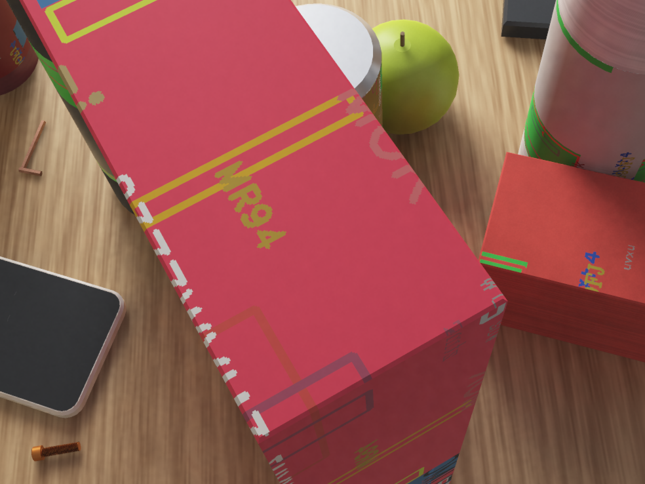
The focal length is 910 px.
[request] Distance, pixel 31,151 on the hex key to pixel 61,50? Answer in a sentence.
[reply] I'd say 36 cm.
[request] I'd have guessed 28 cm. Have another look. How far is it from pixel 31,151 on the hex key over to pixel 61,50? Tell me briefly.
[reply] Straight line: 36 cm.
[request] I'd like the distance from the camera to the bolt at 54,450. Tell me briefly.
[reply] Looks like 48 cm.
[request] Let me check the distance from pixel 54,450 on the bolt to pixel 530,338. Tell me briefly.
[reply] About 26 cm.
